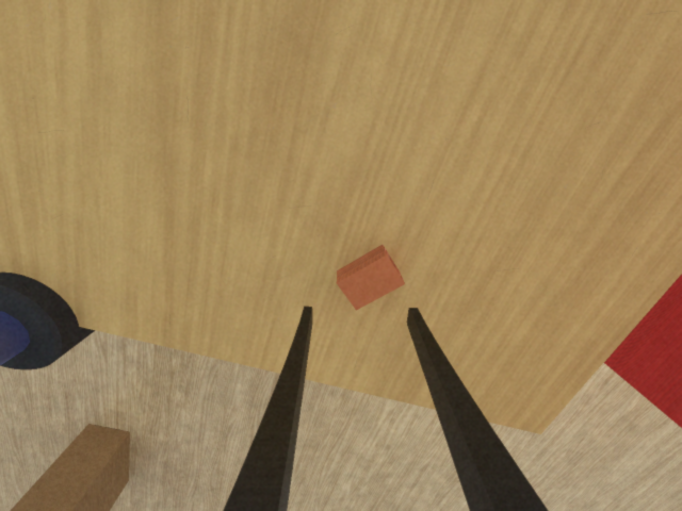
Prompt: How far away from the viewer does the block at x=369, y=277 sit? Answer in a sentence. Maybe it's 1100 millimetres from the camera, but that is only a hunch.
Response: Seen from the camera, the block at x=369, y=277 lies at a depth of 204 millimetres.

